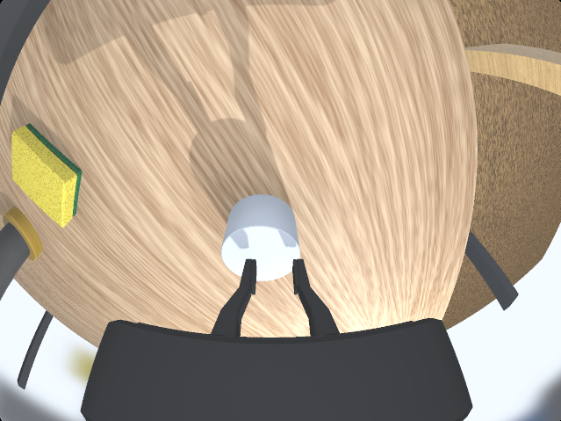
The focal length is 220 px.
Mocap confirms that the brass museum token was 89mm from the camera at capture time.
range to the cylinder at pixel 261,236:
125mm
